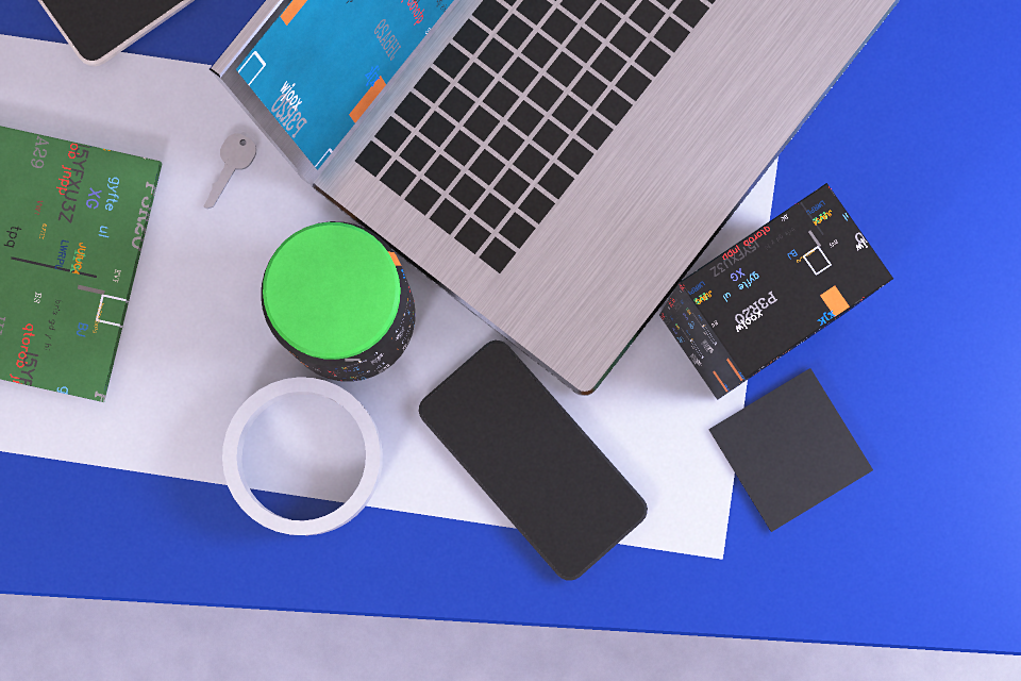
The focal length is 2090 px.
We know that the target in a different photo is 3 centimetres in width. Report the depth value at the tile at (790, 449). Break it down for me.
True size ≈ 7.2 cm
Edge pixels: (739, 480), (841, 419)
Size in pixels = sqrt((841 - 739)^2 + (480 - 419)^2) = 119 px
Depth = focal length * true size / size in pixels = 2090 * 7.2 / 119 = 126.5 cm
